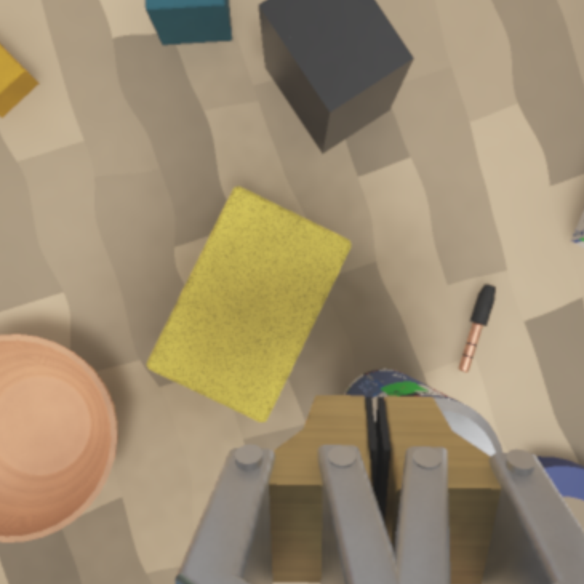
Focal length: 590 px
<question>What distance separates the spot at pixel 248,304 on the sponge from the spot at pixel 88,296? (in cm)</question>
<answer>Roughly 10.3 cm</answer>
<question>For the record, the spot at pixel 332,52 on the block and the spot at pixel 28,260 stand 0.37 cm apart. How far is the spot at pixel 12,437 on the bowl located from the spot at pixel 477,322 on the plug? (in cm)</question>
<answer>Roughly 27.8 cm</answer>
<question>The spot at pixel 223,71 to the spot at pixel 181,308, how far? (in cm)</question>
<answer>Roughly 14.9 cm</answer>
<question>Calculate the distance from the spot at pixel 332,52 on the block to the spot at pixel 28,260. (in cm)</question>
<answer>That 0.37 cm doesn't fit this picture. I'd estimate 21.1 cm.</answer>
